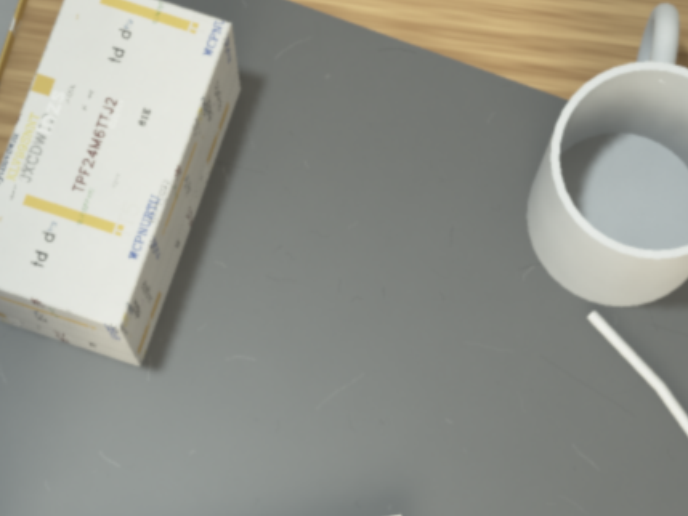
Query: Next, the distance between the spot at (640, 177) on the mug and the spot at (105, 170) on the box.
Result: about 8.8 inches
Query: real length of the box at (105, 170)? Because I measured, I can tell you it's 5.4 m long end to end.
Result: I think there's been a mix-up: it looks like 5.4 inches, not 5.4 m.
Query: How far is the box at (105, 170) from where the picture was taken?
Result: about 25.2 inches
